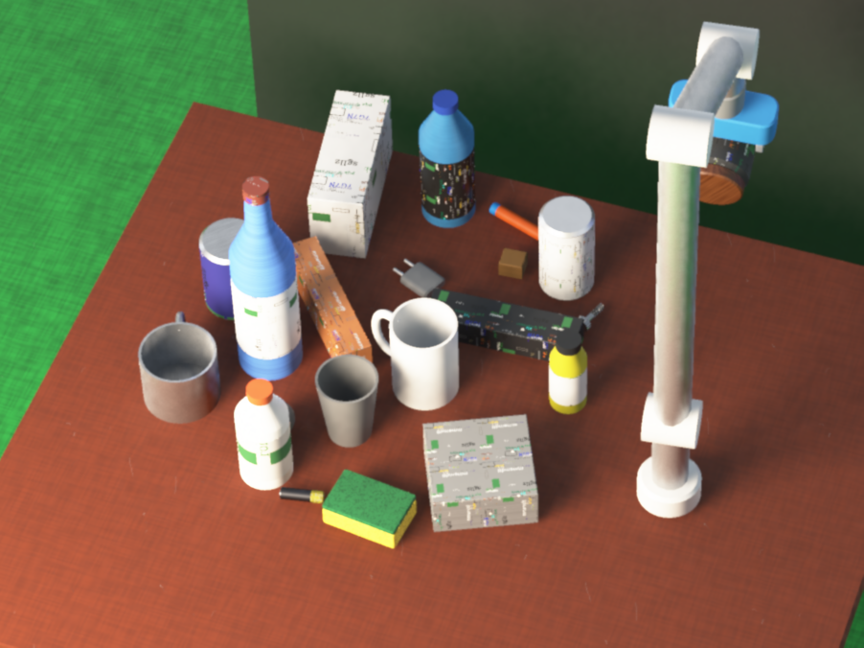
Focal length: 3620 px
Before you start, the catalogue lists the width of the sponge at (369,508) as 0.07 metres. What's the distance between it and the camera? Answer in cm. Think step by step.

True size = 7.0 cm (given)
Edge pixels: (359, 535), (379, 481)
Size in pixels = sqrt((379 - 359)^2 + (535 - 481)^2) = 58 px
Distance = focal length * true size / size in pixels = 3620 * 7.0 / 58 = 436.9 cm
